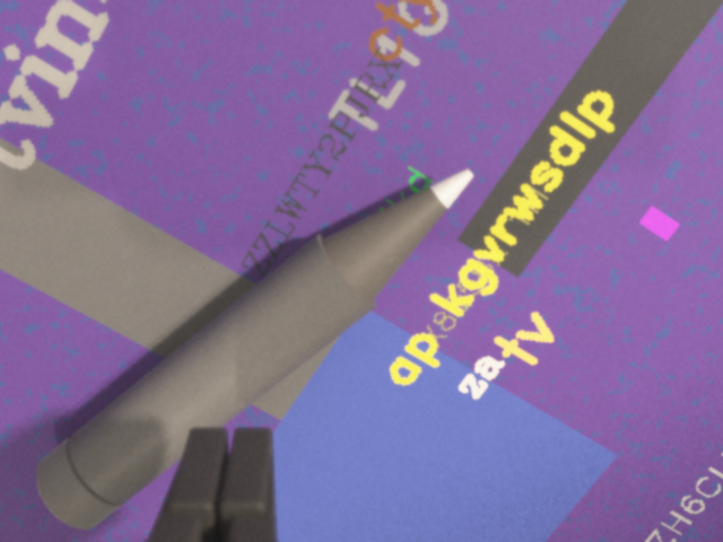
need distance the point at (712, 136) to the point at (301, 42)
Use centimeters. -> Roughly 8.1 cm
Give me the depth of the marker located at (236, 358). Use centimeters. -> Roughly 16 cm
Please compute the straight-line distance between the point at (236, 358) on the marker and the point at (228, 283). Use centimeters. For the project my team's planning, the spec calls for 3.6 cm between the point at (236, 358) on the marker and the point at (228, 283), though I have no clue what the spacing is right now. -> Roughly 1.9 cm
